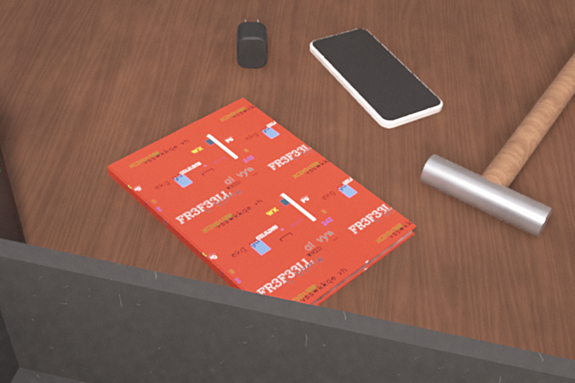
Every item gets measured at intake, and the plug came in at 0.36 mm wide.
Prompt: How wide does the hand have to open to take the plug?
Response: 0.36 mm can't be right. It looks like about 29 mm.

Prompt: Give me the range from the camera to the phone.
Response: 807 mm

